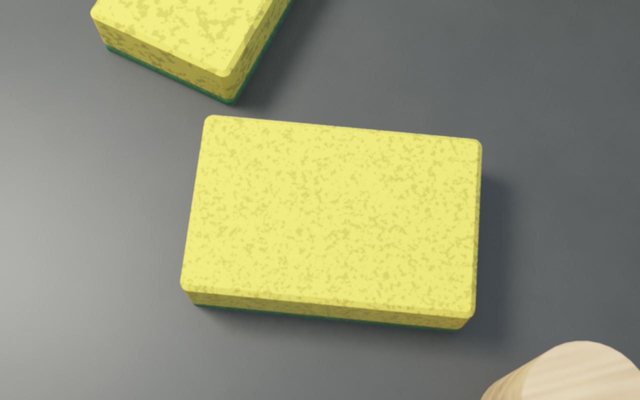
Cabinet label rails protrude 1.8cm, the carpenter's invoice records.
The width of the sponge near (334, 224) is 7.7cm.
